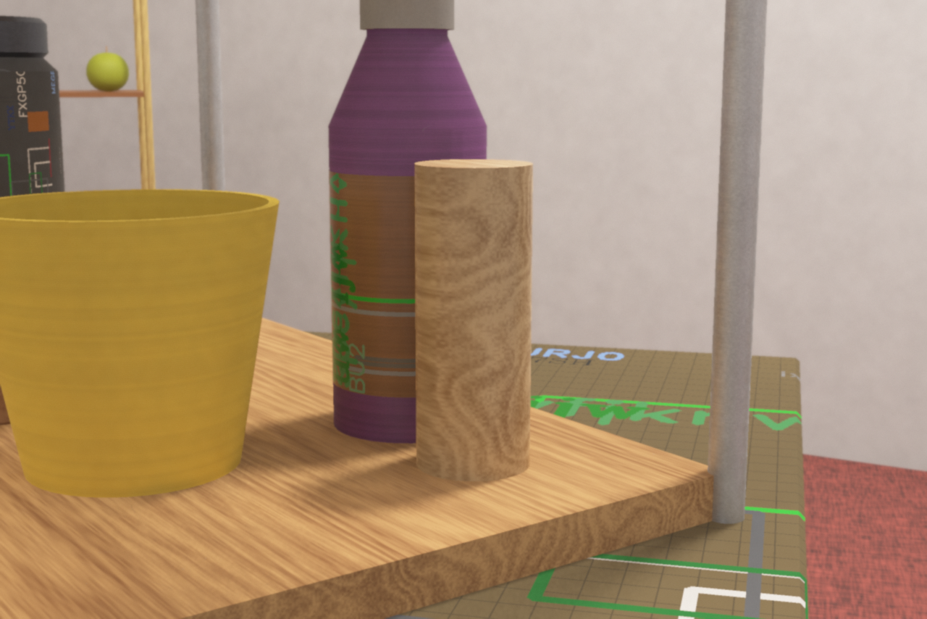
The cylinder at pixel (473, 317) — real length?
approximately 92 mm
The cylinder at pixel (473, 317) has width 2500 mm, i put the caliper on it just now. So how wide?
Roughly 33 mm. The 2500 mm figure must have the wrong number or unit.
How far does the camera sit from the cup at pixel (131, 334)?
approximately 338 mm
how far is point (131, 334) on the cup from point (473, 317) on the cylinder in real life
approximately 93 mm
